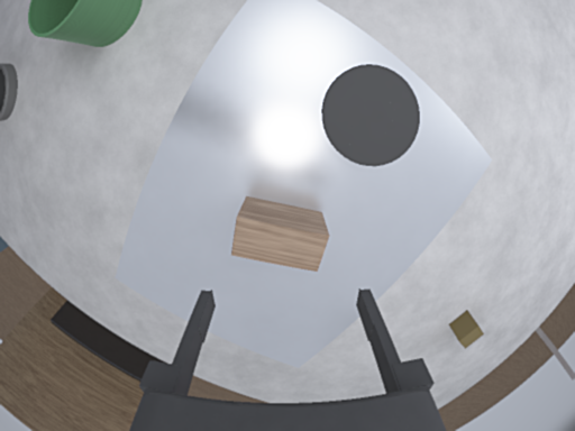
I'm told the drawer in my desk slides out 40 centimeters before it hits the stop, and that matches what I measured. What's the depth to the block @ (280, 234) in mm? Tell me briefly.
The block @ (280, 234) sits about 211 mm away.
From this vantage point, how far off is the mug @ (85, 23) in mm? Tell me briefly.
It's about 126 mm away.
